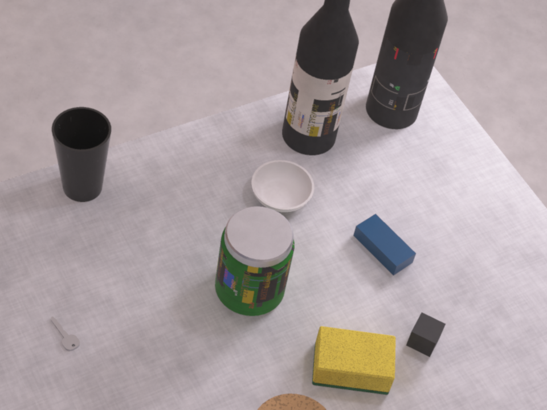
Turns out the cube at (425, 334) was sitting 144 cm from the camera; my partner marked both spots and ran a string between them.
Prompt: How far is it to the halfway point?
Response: 72 cm.

